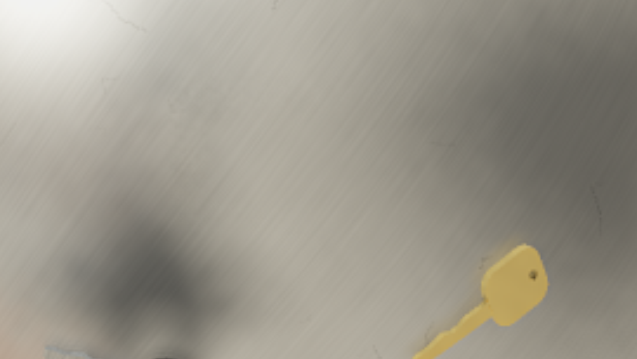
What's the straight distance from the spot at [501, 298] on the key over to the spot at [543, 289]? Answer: 2cm
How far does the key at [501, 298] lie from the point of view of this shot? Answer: 20cm
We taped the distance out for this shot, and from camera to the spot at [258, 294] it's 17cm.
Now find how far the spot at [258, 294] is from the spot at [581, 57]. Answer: 14cm
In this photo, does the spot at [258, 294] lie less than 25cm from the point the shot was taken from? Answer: yep
